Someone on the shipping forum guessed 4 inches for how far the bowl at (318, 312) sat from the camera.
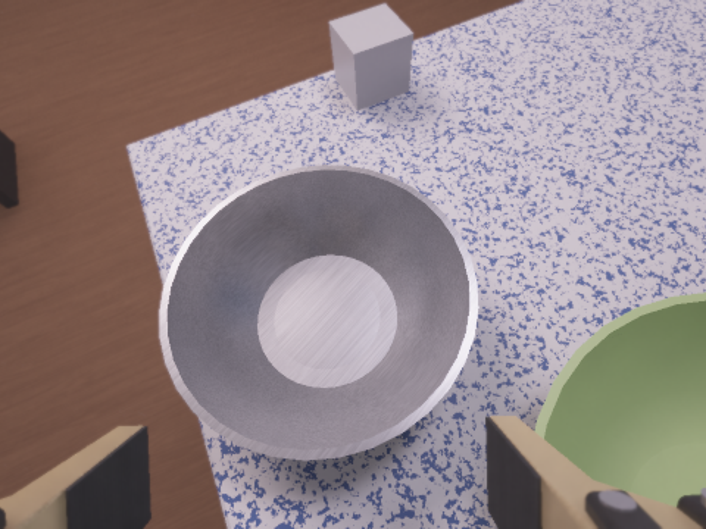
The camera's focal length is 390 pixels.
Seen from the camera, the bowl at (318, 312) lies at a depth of 7.4 inches.
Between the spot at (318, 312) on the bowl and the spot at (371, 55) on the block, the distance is 6 inches.
